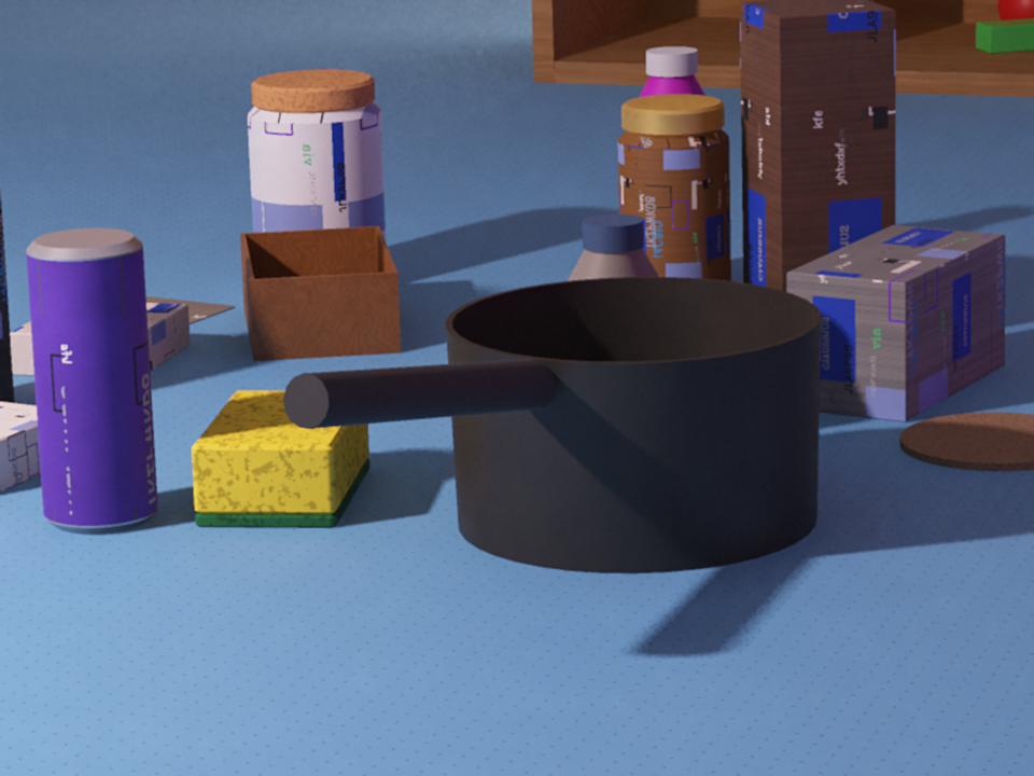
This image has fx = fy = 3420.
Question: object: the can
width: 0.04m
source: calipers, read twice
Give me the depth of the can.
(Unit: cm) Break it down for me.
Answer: Real size ≈ 4.0 cm (given)
Opposite edges: (35, 384), (150, 377)
Size in pixels = √((150 - 35)² + (384 - 377)²) = 115 px
Depth = focal length · real size / size in pixels = 3420 · 4.0 / 115 = 119.0 cm
